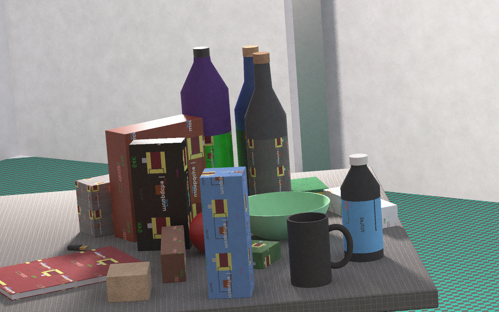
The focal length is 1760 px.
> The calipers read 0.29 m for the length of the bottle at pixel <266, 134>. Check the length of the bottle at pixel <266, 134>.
0.29 m
